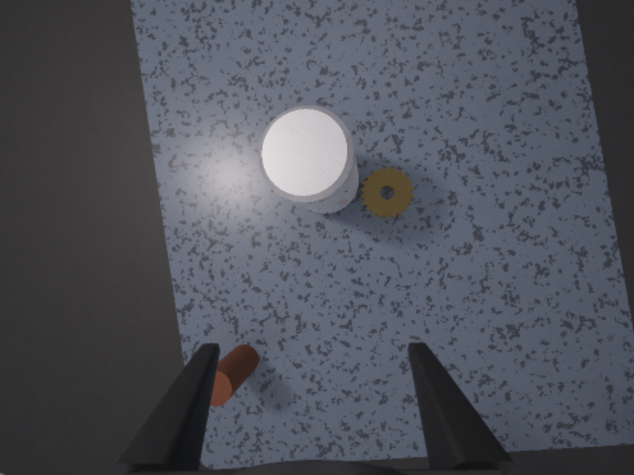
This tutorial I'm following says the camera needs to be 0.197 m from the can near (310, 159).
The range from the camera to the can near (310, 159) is 0.234 m.
